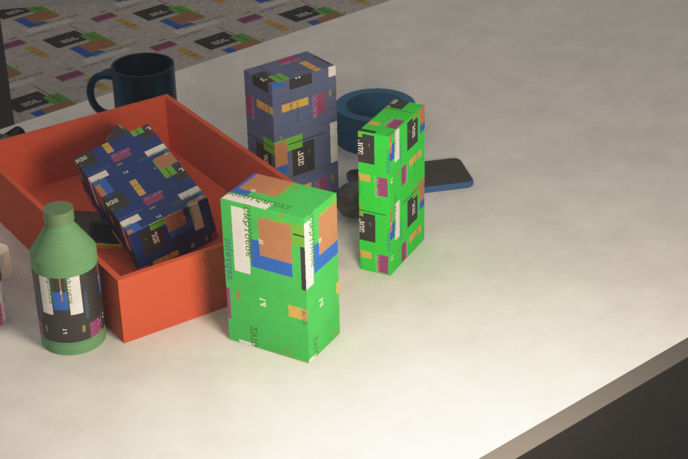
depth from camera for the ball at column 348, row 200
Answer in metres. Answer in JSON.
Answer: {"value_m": 1.8}
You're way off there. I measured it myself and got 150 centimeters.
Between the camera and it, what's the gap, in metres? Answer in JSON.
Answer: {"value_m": 1.5}
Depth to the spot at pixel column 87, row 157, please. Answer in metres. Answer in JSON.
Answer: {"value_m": 1.48}
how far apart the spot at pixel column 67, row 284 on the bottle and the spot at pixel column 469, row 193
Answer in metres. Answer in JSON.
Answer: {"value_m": 0.46}
